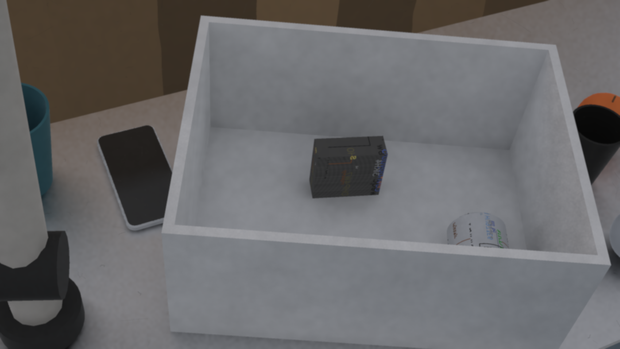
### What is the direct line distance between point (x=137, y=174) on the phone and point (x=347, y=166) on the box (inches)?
It comes to 9.7 inches.

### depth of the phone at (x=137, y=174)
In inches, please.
The camera is 38.3 inches from the phone at (x=137, y=174).

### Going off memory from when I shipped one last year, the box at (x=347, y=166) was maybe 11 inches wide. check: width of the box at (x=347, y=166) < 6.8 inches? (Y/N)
Y

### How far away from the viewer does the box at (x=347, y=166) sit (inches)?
I'd estimate 37.1 inches.

